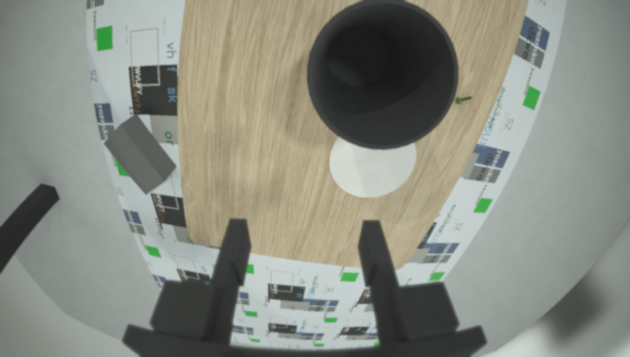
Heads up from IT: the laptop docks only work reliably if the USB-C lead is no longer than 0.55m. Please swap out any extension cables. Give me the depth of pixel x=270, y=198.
0.293m.
